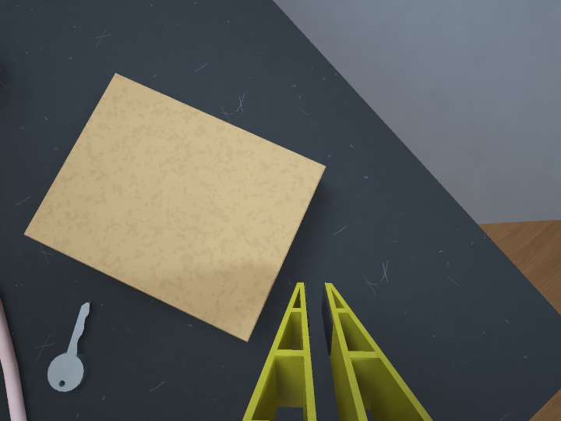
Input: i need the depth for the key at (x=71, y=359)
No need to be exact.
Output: Approximately 6 inches.
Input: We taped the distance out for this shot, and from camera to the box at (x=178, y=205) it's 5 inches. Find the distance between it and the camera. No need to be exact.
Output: You said it's 5 inches.
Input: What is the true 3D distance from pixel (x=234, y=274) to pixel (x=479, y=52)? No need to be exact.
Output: Straight line: 12 inches.
